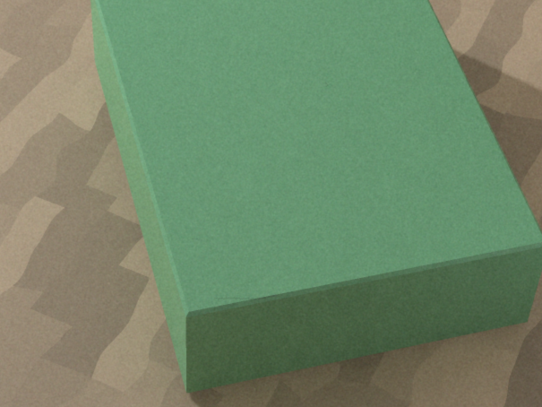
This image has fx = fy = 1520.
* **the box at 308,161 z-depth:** 35.9 centimetres
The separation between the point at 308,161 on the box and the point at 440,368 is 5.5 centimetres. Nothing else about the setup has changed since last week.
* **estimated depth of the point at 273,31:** 36.7 centimetres
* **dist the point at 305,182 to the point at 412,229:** 2.6 centimetres
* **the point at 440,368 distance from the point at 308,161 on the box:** 5.5 centimetres
